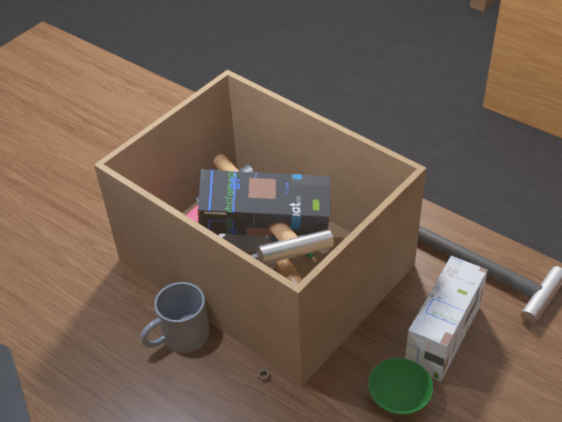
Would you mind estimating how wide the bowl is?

I'd put it at 0.09 m.

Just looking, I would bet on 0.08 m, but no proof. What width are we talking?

Roughly 0.09 m.

